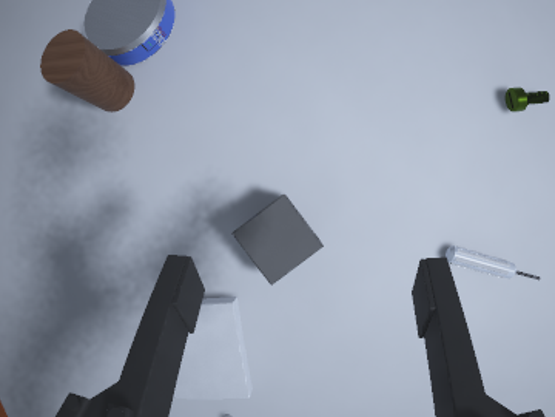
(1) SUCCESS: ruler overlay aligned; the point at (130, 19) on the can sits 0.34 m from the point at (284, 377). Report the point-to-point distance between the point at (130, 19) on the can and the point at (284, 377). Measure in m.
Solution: 0.34 m
